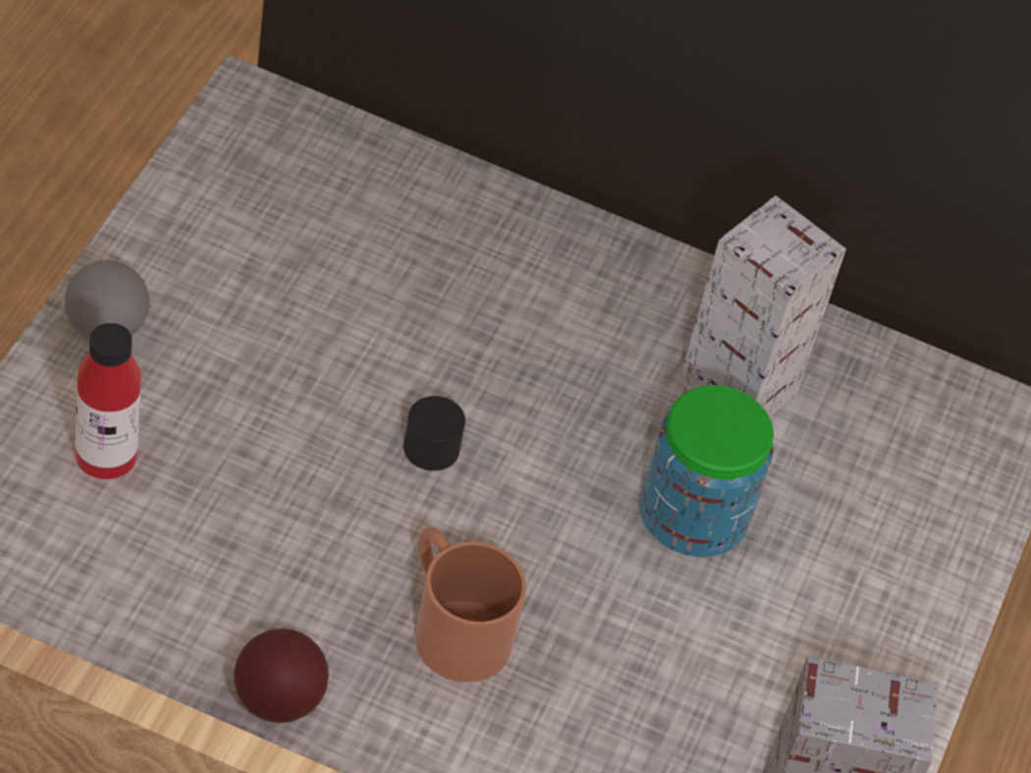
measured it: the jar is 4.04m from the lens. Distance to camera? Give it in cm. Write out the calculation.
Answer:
Depth ≈ 404.0 cm (given)
Answer: 404.0 cm
